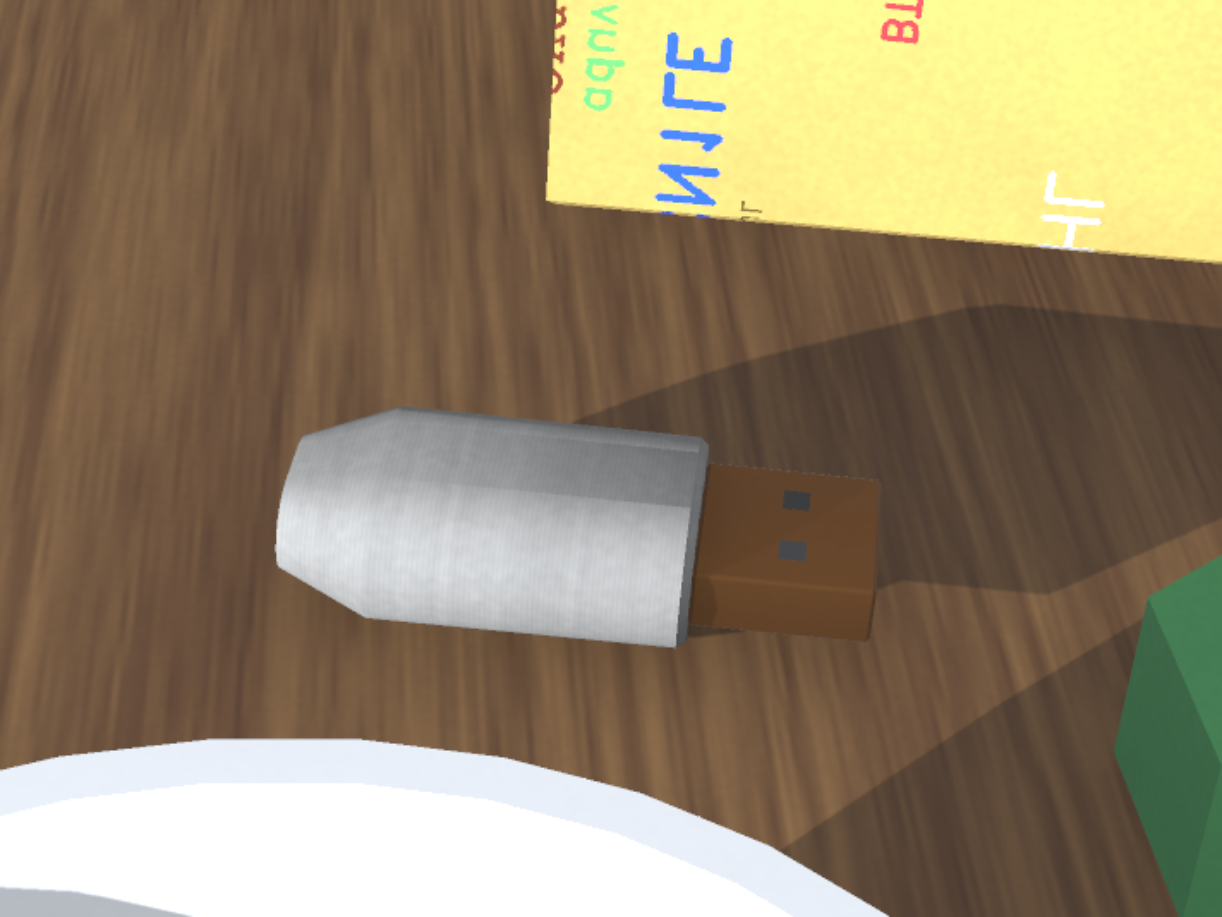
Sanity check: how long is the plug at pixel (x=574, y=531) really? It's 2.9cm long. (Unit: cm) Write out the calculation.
True size: about 2.9 cm, as given
No estimate is needed, so the answer is 2.9 cm.
